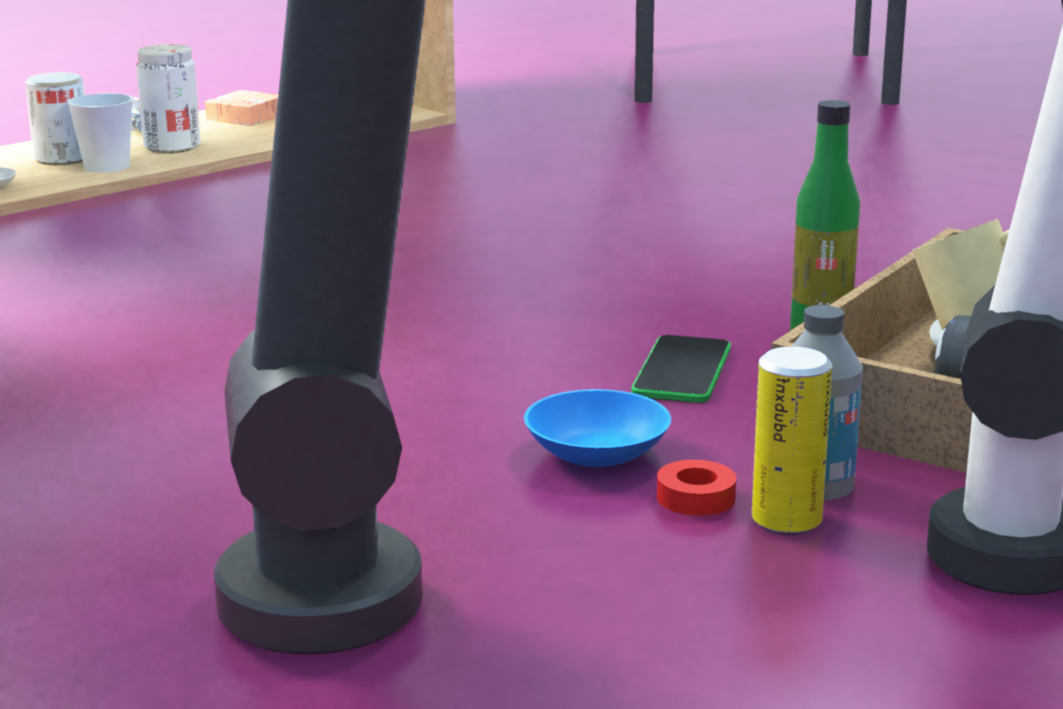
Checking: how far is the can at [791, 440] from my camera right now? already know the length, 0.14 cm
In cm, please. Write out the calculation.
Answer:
0.14 cm can't be right, so I'll go by the picture.
Physical size ≈ 14.0 cm
Endpoints: (787, 535), (796, 347)
Apparent size = √((796 − 787)² + (535 − 347)²) = 188 px
Focal length ≈ 1690 px
Distance = focal length × physical size / apparent size = 1690 × 14.0 / 188 = 125.9 cm
